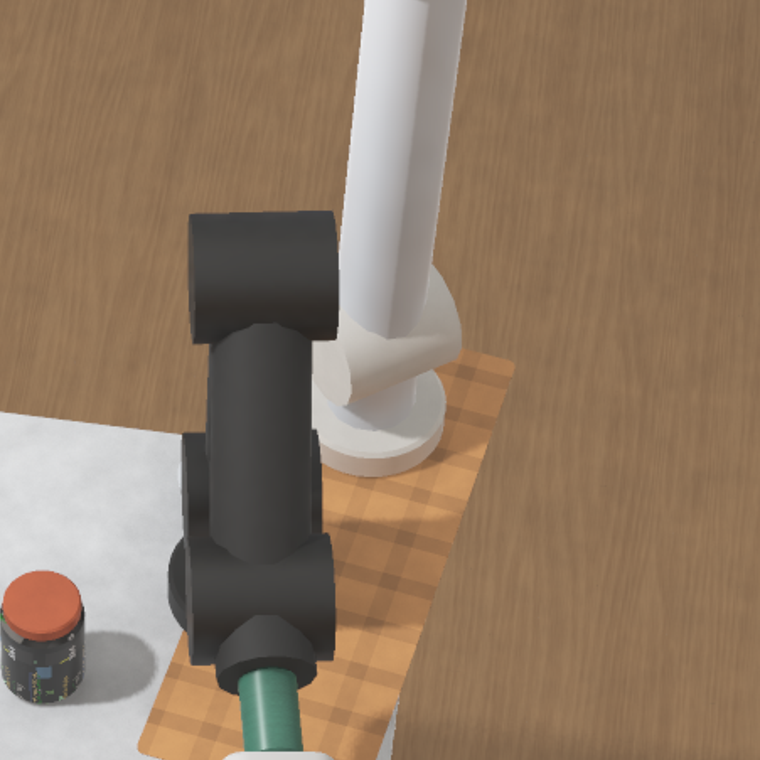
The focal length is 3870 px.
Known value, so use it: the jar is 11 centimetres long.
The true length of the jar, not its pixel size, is 11 centimetres.
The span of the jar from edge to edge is 7 centimetres.
